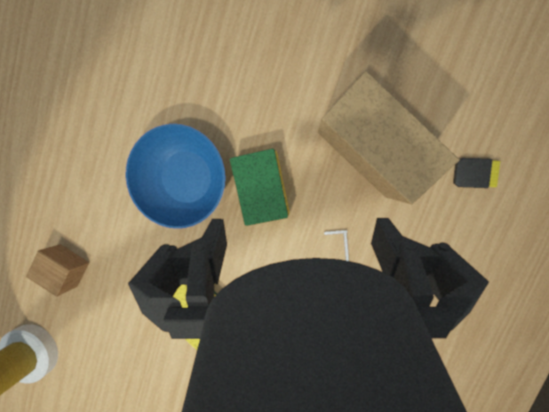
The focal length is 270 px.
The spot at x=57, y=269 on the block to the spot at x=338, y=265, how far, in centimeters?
roughly 45.5 cm
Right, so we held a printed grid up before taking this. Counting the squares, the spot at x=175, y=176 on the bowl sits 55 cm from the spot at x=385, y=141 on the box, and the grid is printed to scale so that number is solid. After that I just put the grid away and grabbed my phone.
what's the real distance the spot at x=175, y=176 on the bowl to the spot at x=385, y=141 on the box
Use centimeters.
55 cm
